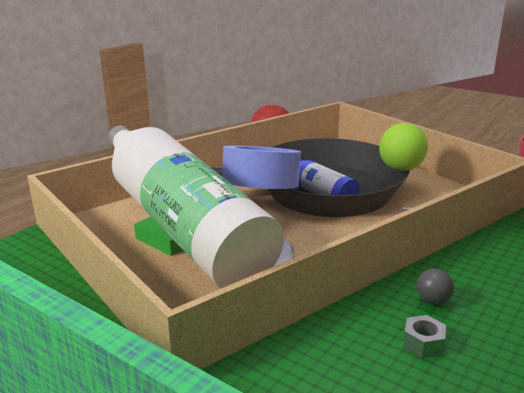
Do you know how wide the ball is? About 1.5 inches
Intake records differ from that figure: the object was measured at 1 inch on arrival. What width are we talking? 1 inch
